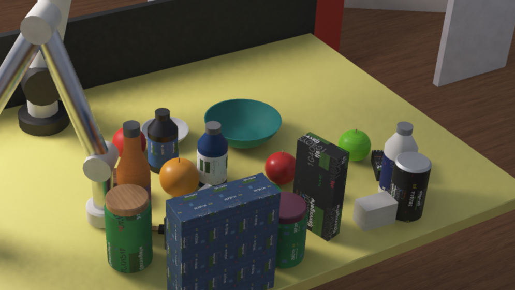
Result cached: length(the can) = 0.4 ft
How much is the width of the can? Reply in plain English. The can has a width of 0.2 ft.
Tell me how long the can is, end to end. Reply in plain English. The longest visible dimension of the can is 0.4 ft.
